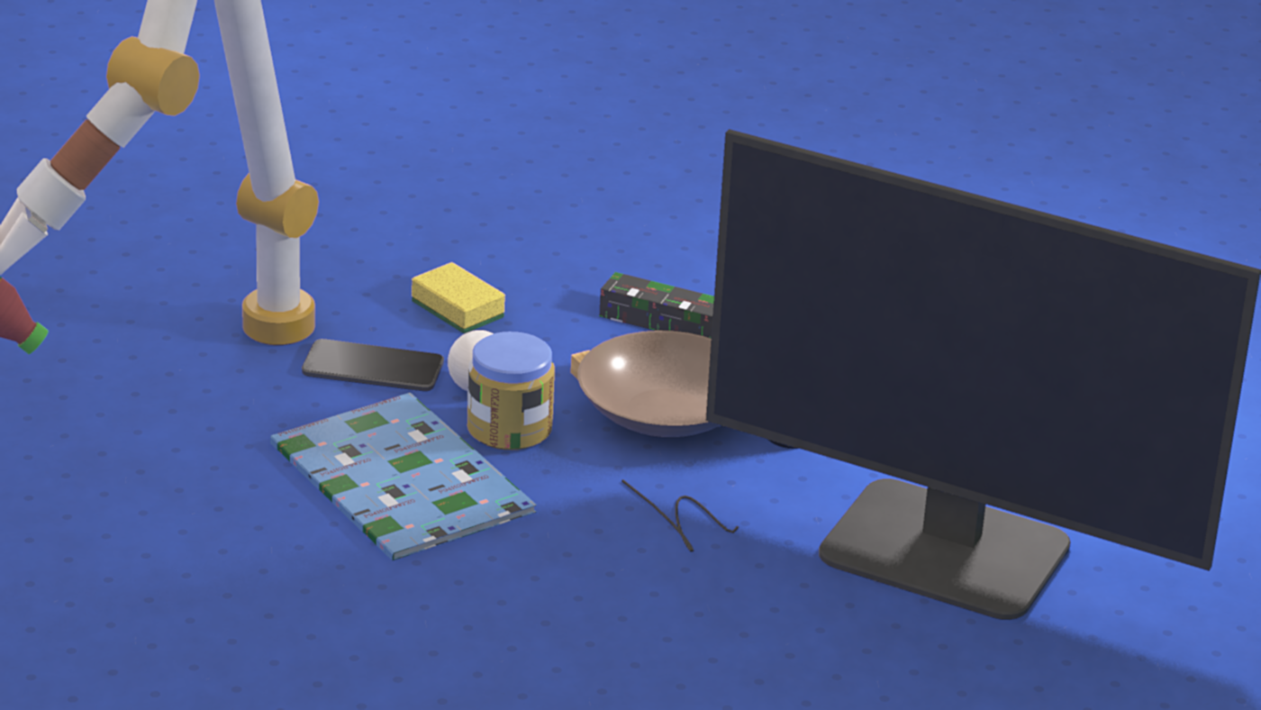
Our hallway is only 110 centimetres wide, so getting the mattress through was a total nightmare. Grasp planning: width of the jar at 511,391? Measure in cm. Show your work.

Depth ≈ 340.6 cm
Edge pixels: (469, 389), (553, 392)
Size in pixels = sqrt((553 - 469)^2 + (392 - 389)^2) = 84 px
Focal length ≈ 3310 px
Actual size = depth * size in pixels / focal length = 340.6 * 84 / 3310 = 8.6 cm
